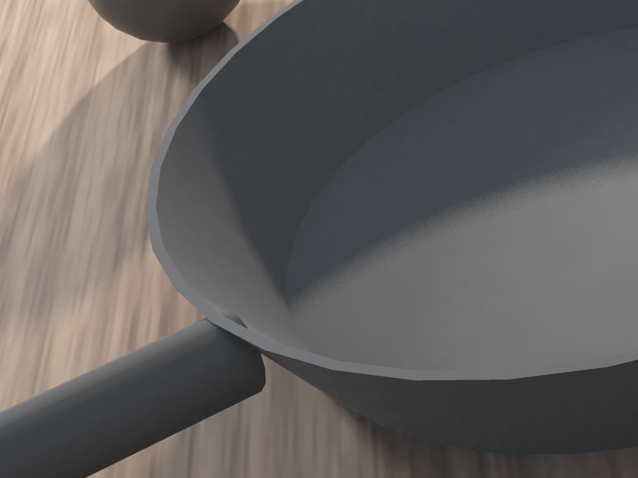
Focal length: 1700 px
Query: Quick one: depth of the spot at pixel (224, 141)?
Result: Approximately 49.8 centimeters.
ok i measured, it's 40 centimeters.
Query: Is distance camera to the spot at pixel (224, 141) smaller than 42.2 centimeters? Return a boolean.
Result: True
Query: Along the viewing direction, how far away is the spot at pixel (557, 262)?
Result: Approximately 36.2 centimeters.
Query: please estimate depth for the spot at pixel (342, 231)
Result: Approximately 39.6 centimeters.
